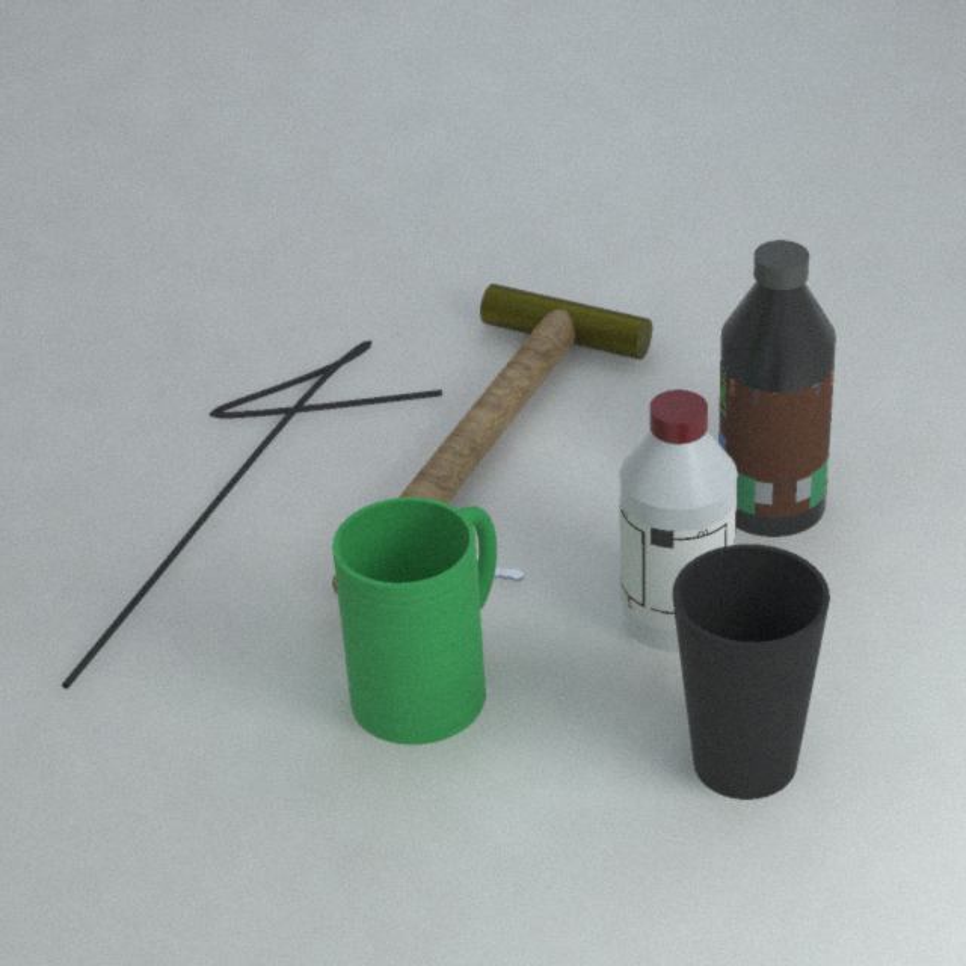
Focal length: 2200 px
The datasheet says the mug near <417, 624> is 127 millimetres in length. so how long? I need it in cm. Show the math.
Actual span = 12.7 cm, as given
There's nothing to calculate: the length is 12.7 cm.
